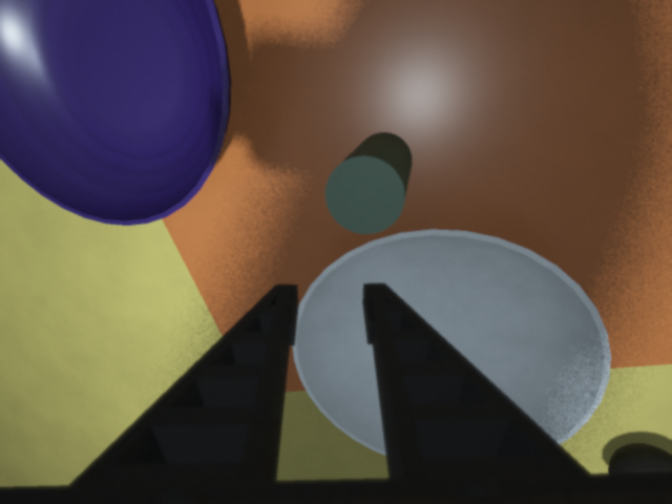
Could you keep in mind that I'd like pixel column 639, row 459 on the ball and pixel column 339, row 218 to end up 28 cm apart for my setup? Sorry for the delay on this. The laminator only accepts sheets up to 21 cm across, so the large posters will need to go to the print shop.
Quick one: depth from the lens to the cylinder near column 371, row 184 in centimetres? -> Around 14 cm
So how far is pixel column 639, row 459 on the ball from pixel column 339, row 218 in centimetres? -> Around 24.2 cm
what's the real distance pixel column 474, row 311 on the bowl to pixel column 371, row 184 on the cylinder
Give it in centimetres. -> Around 12.7 cm
